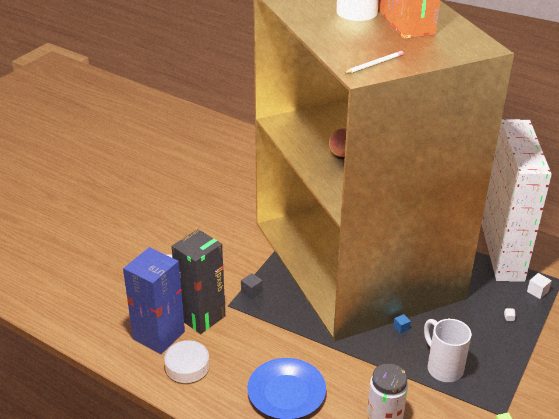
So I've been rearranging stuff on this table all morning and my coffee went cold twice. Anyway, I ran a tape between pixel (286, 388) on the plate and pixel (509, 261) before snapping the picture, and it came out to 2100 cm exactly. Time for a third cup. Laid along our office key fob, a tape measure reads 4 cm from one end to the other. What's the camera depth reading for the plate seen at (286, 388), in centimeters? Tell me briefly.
161 cm, roughly.

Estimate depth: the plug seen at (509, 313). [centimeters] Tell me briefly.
Approximately 175 cm.

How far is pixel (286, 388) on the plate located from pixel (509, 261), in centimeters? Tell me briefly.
It looks closer to 57 cm, so I'd double-check that 2100 cm.

